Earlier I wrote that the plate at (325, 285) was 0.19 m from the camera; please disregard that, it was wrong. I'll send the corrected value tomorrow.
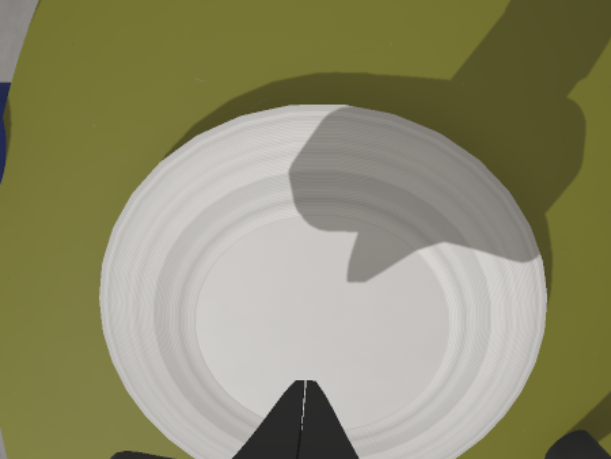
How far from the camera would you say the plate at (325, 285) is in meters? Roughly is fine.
roughly 0.21 m

